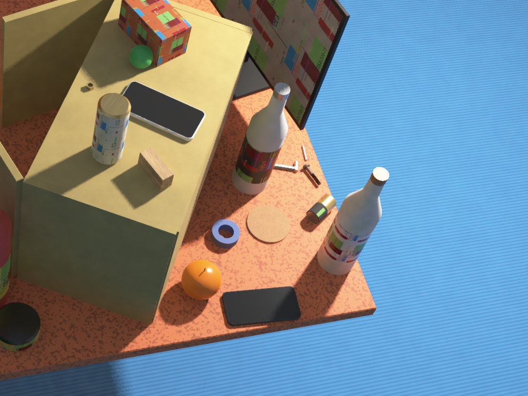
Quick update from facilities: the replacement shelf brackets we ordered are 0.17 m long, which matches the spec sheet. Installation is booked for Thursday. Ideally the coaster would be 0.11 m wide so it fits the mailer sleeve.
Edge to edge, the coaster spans 0.09 m.
